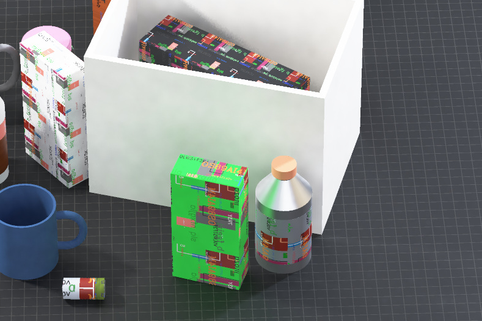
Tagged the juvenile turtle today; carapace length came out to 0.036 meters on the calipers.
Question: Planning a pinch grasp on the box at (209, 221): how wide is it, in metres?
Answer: Maybe 0.09 meters.

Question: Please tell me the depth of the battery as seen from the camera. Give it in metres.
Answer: I'd estimate 3.84 meters.

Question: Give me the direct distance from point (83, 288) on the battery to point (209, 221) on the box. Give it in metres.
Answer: The distance is about 0.17 meters.

